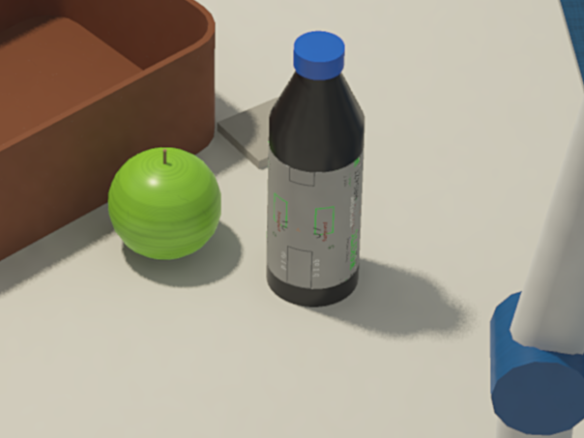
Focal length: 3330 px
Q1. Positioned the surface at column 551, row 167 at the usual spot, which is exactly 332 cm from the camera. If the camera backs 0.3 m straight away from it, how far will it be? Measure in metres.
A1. 3.62 m

